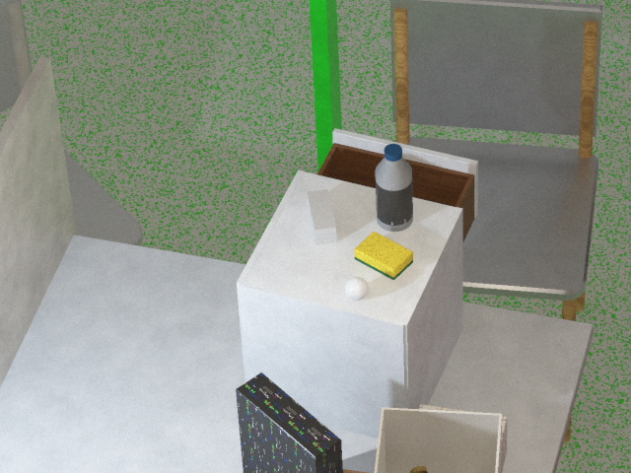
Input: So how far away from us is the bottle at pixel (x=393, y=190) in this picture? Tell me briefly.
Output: Close to 4.38 meters.
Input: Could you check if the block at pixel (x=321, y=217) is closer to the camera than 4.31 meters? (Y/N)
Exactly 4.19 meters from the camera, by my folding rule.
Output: Y.
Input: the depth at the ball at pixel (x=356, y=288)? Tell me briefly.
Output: 4.08 meters.
